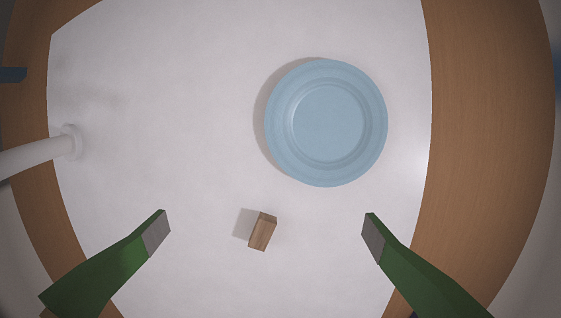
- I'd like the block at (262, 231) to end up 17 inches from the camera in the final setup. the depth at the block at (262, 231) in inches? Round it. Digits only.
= 13
